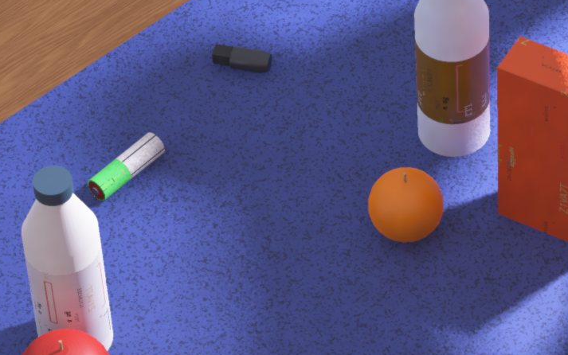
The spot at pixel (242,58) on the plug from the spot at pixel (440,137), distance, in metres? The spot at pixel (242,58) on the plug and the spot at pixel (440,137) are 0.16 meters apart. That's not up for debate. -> 0.16 meters.
